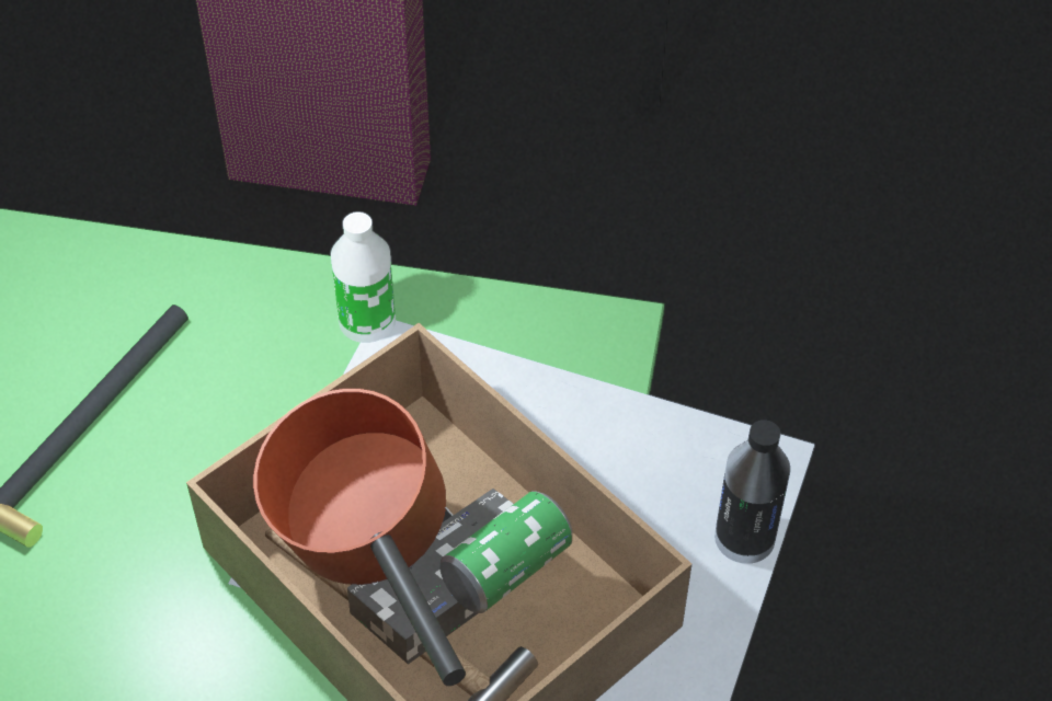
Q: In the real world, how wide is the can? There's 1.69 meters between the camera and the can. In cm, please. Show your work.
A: Depth = 169.0 cm, as given
Edges: (486, 525), (526, 578)
Span in the image = √((526 − 486)² + (578 − 525)²) = 66 px
Focal length ≈ 1770 px
Real span = depth × span in the image / focal length = 169.0 × 66 / 1770 = 6.3 cm
